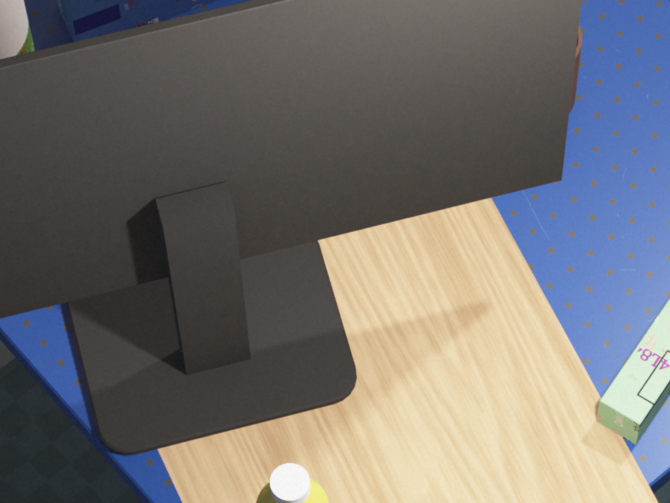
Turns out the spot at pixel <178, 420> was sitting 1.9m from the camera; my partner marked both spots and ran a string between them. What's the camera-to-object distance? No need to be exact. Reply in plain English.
Depth: 1.9m.
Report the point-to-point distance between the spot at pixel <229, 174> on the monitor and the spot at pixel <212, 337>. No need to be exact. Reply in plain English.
Straight line: 0.2m.
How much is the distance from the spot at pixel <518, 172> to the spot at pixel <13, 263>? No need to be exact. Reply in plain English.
Straight line: 0.3m.
